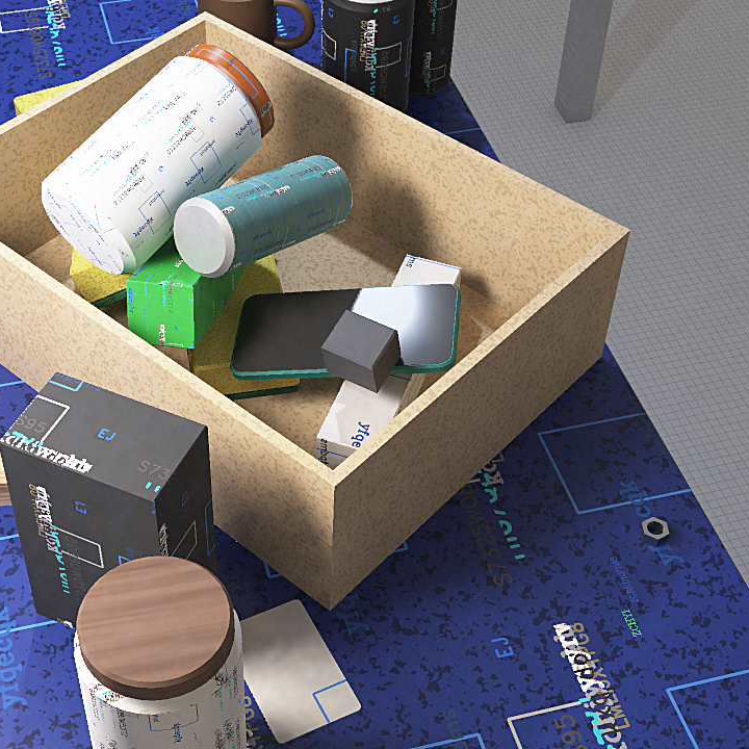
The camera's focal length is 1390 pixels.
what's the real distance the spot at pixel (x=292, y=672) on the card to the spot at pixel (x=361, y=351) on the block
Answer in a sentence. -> The direct distance between the spot at pixel (x=292, y=672) on the card and the spot at pixel (x=361, y=351) on the block works out to 20.5 cm.
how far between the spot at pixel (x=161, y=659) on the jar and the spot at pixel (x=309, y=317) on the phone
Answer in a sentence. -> Going straight from the spot at pixel (x=161, y=659) on the jar to the spot at pixel (x=309, y=317) on the phone covers 35.5 cm.
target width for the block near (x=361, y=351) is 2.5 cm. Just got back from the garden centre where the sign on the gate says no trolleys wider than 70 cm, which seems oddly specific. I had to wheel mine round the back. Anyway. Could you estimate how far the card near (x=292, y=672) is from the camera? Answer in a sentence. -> Measured from the camera, the card near (x=292, y=672) is 82.9 cm away.
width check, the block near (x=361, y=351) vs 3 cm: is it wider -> yes
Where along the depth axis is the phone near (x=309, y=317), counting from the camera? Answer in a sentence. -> The range from the camera to the phone near (x=309, y=317) is 96 cm.
